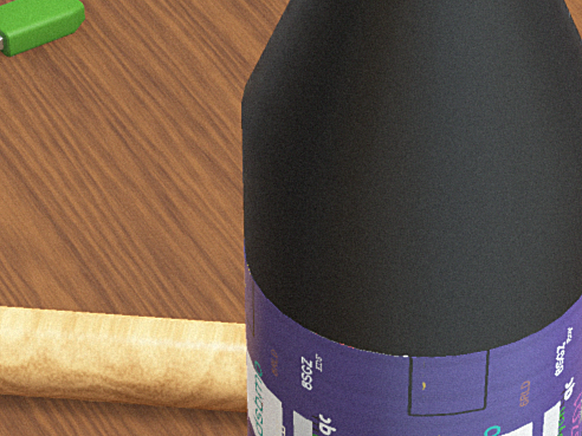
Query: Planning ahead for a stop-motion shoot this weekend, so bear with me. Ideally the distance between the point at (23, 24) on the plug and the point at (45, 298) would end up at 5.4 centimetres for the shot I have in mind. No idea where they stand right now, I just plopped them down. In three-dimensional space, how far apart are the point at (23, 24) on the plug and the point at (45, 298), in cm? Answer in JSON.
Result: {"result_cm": 13.3}
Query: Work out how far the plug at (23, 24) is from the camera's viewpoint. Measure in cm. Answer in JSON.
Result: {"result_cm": 88.2}
